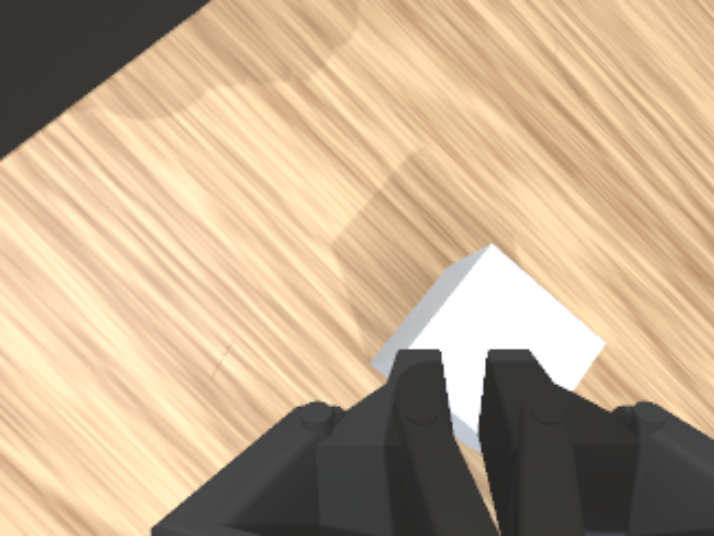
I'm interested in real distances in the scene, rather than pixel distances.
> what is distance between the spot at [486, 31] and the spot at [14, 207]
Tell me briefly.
Somewhere around 0.208m.
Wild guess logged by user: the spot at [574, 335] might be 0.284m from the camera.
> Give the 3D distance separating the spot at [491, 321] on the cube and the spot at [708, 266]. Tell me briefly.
approx 0.141m
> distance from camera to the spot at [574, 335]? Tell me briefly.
Somewhere near 0.193m.
